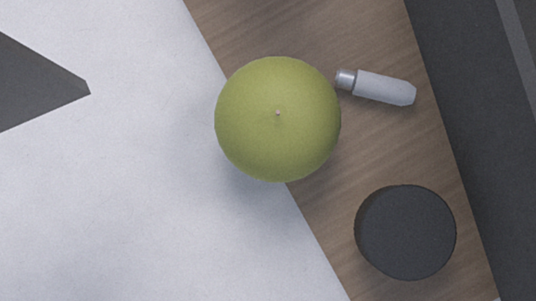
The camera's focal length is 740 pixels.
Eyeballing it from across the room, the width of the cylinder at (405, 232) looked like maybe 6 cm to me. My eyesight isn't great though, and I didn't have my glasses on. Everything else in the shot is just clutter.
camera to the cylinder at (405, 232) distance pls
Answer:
The camera is separated from the cylinder at (405, 232) by 46.3 cm.
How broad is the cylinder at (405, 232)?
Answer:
In reality, the cylinder at (405, 232) is 6.4 cm wide.
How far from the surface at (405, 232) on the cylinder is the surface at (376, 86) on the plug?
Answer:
The surface at (376, 86) on the plug and the surface at (405, 232) on the cylinder are 10.1 cm apart.
